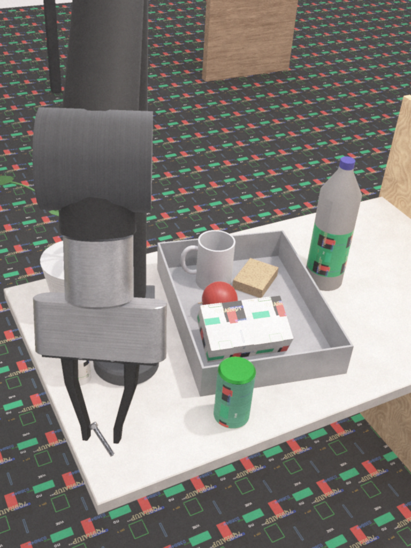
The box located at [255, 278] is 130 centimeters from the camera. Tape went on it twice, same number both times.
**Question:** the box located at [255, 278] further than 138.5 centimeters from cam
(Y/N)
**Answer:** N

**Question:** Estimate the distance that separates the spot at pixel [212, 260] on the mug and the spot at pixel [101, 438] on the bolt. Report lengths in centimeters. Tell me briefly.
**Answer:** I get 65.9 centimeters.

